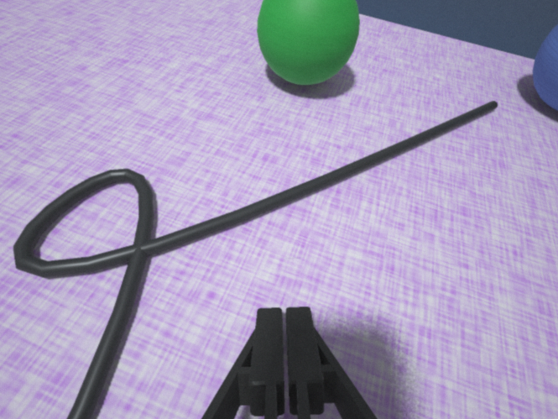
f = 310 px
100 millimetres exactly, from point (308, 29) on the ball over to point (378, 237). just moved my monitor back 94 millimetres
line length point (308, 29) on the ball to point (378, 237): 100 millimetres
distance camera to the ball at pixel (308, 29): 145 millimetres
